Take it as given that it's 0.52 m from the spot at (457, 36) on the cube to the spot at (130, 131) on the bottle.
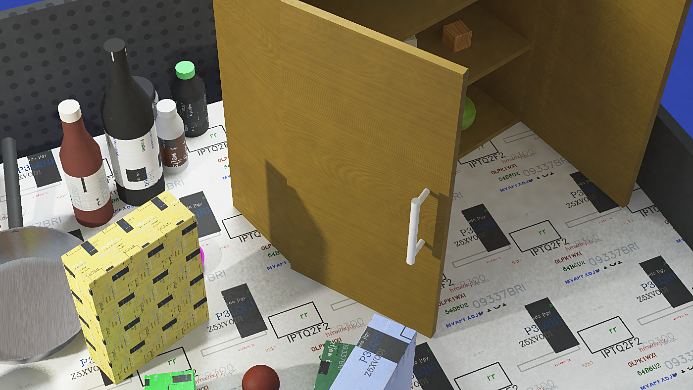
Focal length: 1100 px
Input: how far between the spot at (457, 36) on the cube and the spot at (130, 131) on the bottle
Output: 0.52 m
